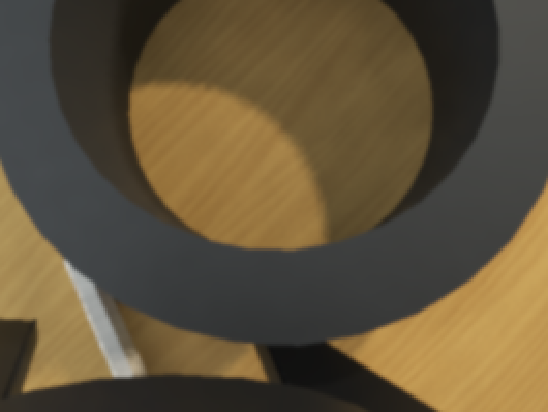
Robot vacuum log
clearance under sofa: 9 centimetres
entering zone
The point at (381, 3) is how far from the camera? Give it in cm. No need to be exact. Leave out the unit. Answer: 13
